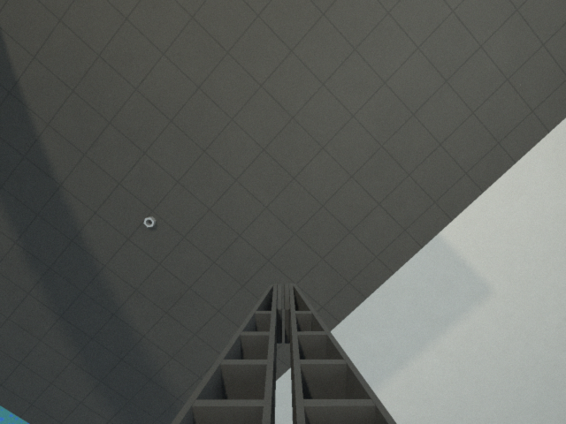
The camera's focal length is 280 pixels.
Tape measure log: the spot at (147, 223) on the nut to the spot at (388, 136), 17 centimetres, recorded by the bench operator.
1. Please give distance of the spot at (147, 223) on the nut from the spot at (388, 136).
17 centimetres
